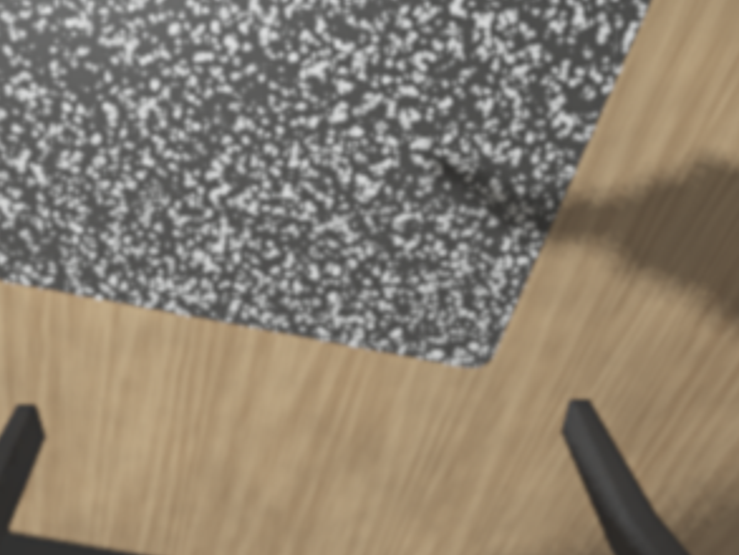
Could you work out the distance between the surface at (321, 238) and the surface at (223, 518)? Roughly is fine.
Close to 0.23 metres.
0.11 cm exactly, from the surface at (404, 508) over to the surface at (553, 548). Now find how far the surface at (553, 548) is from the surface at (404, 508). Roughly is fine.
About 0.11 metres, going by the photo. Is 0.11 cm a typo?
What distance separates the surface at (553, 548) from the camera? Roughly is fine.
0.49 metres, roughly.
